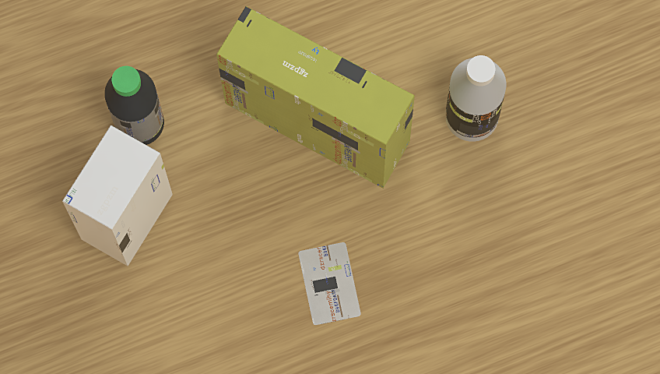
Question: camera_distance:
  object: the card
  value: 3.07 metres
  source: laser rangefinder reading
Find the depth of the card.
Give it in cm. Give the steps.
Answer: Depth = 307.0 cm (as stated)
No estimate is needed, so the answer is 307.0 cm.
